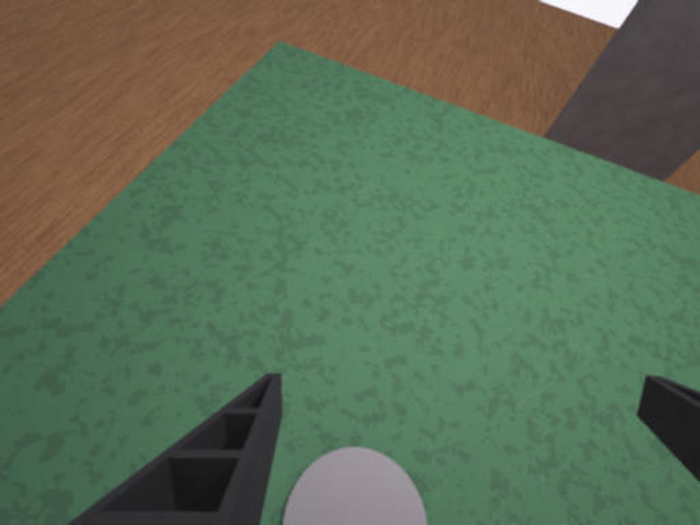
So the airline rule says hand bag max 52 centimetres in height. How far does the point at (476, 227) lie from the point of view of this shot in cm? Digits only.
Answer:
43.7
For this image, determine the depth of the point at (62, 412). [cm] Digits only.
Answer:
26.3
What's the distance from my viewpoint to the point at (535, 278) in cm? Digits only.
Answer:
41
